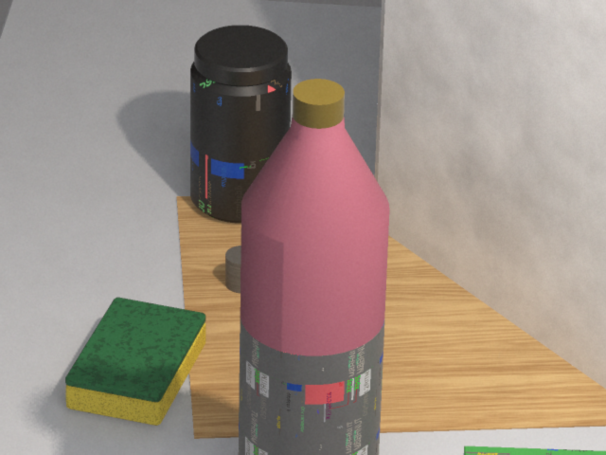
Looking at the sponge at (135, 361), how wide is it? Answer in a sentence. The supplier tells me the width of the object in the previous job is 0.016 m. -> The sponge at (135, 361) measures 0.07 m across.
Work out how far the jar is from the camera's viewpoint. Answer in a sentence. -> Along the camera's viewing axis, the jar is 2.11 m out.
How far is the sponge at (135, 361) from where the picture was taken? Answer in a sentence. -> In camera coordinates, the sponge at (135, 361) has a depth of 1.97 m.
